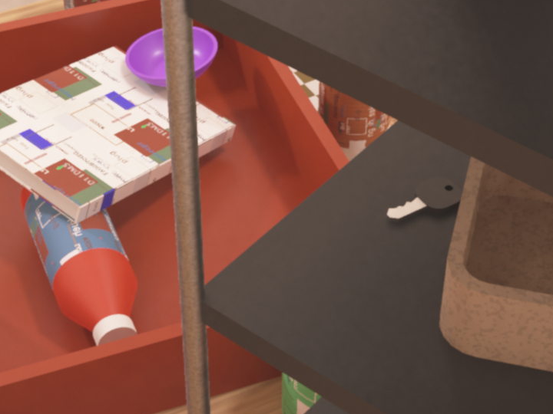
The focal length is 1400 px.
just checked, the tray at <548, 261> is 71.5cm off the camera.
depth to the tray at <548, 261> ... 71.5cm
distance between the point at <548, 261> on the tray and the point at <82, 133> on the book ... 64.3cm
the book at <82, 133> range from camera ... 126.9cm
